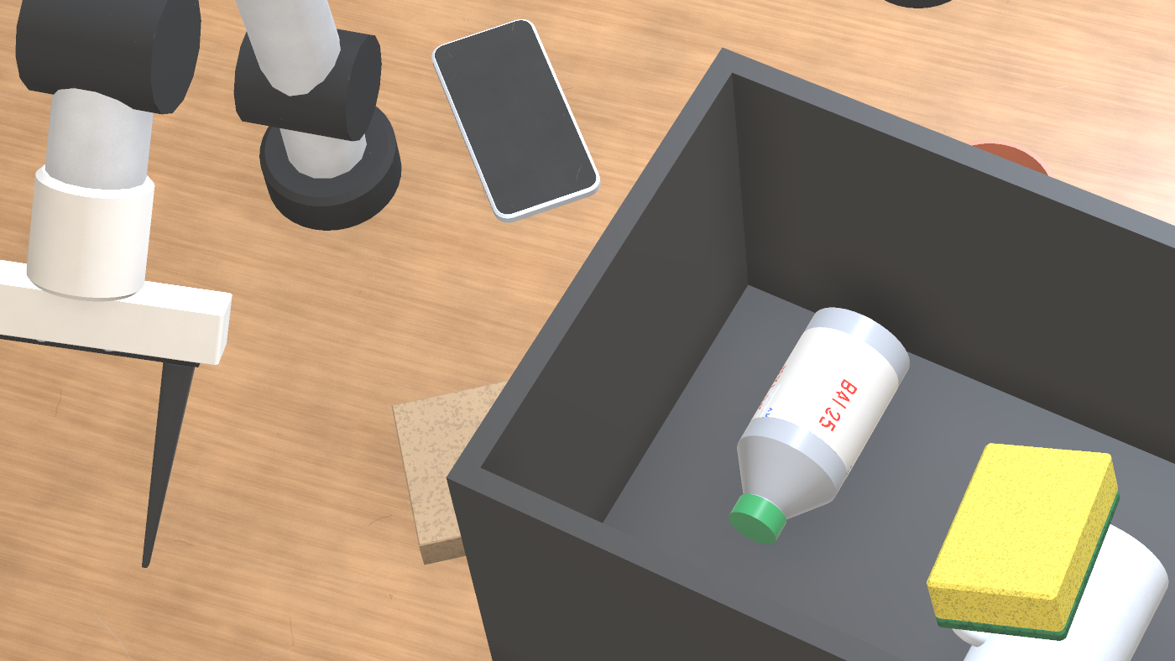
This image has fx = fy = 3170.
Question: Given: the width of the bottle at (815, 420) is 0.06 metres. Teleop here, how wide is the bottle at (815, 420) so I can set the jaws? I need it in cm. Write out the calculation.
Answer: True span = 6.0 cm (from the question)
No estimate is needed, so the answer is 6.0 cm.
